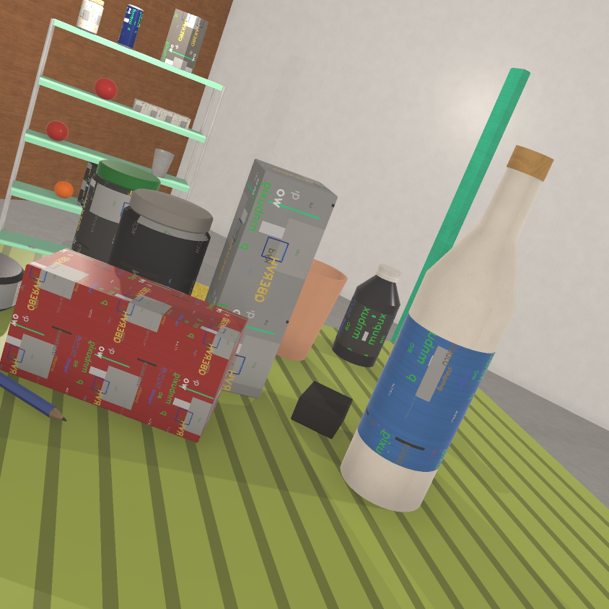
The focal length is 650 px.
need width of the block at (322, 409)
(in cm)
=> 4.6
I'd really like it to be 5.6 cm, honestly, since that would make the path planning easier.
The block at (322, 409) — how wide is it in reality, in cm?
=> 4.6
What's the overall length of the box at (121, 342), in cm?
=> 16.7
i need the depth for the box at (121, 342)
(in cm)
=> 49.5
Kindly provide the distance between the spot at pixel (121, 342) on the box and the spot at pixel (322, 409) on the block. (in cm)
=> 20
